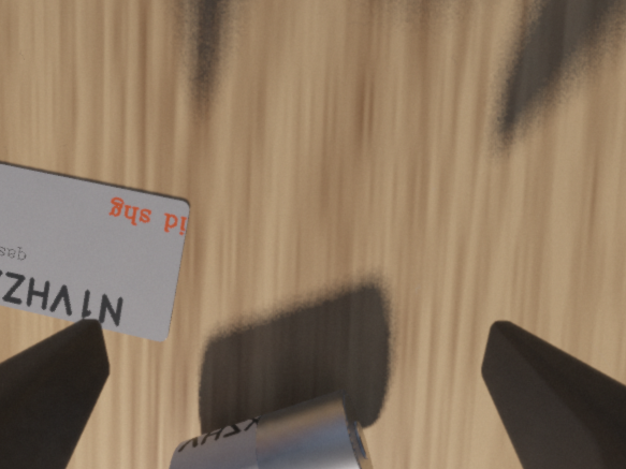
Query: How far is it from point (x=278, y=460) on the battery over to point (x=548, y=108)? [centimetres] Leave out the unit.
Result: 14
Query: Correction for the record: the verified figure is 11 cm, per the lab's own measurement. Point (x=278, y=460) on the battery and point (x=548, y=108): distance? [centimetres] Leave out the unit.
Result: 11
